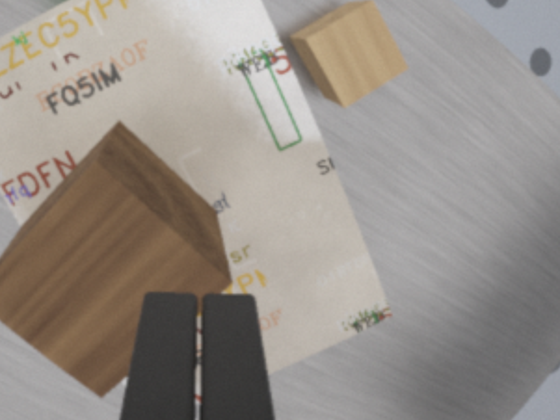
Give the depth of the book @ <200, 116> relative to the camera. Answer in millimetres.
191 millimeters or so.

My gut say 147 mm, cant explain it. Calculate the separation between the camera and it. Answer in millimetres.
The camera is 191 millimeters from the book @ <200, 116>.

